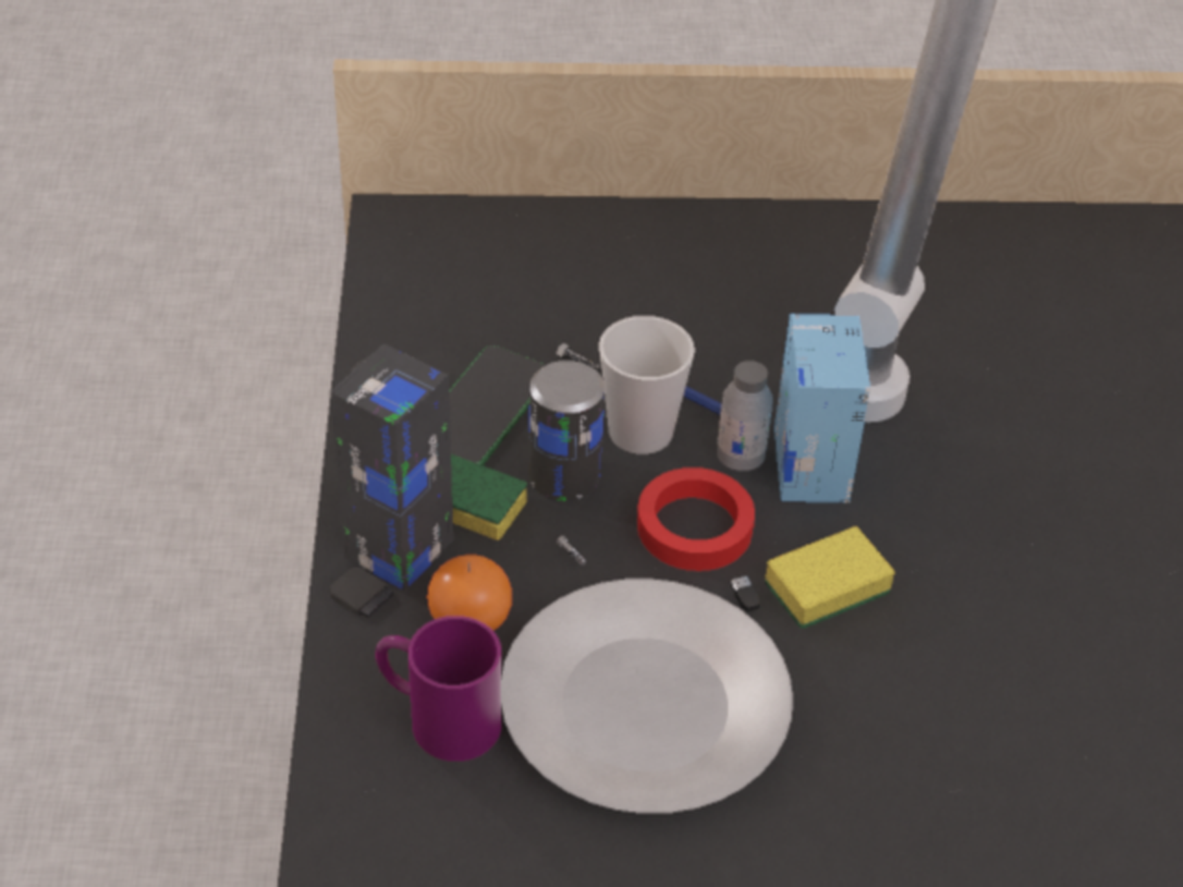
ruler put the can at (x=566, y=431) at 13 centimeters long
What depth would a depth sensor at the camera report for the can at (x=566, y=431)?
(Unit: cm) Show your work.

Actual size ≈ 13.0 cm (given)
Opposite edges: (563, 500), (568, 361)
Size in pixels = √((568 - 563)² + (500 - 361)²) = 139 px
Focal length ≈ 1900 px
Distance = focal length × actual size / size in pixels = 1900 × 13.0 / 139 = 177.7 cm
